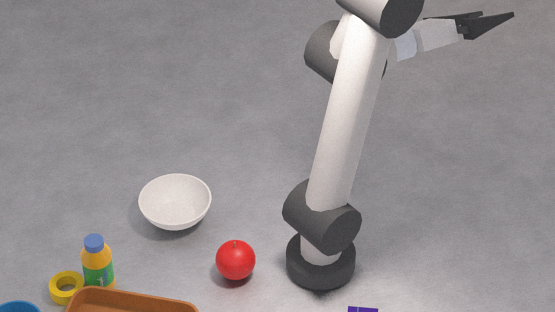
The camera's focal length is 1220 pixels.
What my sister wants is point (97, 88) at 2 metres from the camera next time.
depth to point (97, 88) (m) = 2.28
